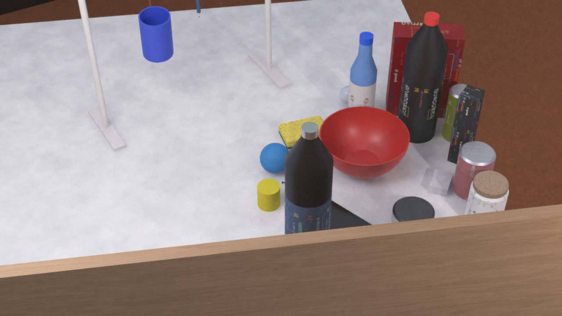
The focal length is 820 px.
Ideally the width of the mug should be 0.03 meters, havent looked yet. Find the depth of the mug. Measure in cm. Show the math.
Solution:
Real span ≈ 6.6 cm
Opposite edges: (140, 35), (171, 32)
Span in pixels = √((171 - 140)² + (35 - 32)²) = 31 px
Distance = focal length · real span / span in pixels = 820 · 6.6 / 31 = 174.6 cm
